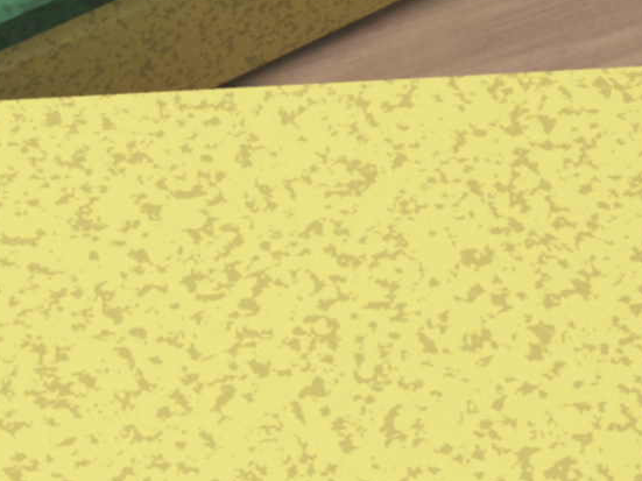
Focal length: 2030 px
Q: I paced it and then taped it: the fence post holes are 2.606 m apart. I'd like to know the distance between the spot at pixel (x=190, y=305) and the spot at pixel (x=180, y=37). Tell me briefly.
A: 0.057 m or so.
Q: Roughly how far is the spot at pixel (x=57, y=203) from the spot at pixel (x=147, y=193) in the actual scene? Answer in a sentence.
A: I'd say 0.009 m.
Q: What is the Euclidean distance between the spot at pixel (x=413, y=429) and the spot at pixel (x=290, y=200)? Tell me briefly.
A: 0.03 m or so.
